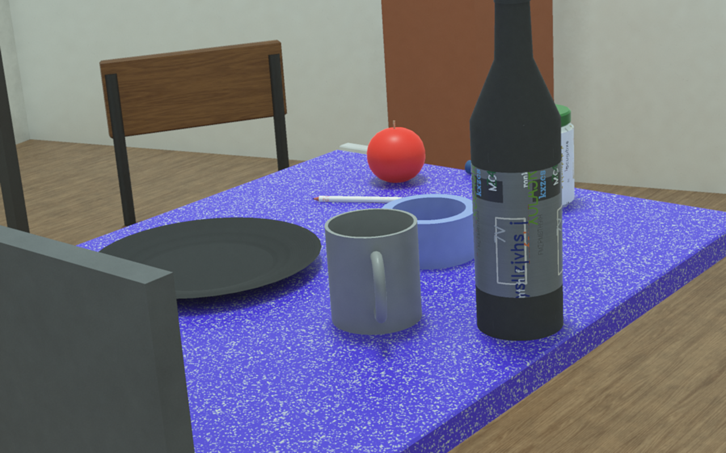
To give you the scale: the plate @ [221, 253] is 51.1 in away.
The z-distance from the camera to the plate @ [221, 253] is 51.1 in.
